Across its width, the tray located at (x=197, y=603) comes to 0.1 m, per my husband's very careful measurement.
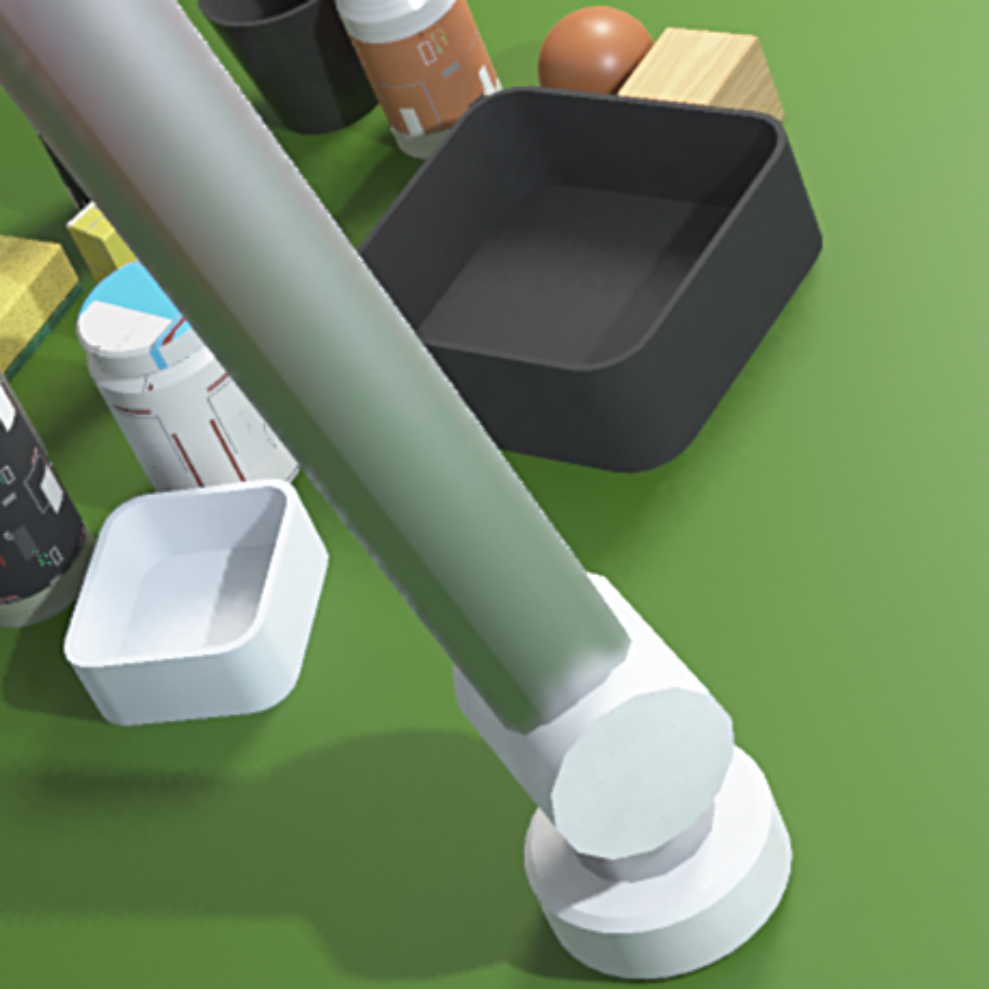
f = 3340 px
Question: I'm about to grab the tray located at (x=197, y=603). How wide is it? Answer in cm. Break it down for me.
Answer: Actual size ≈ 10.0 cm (from the question)
No estimate is needed, so the answer is 10.0 cm.
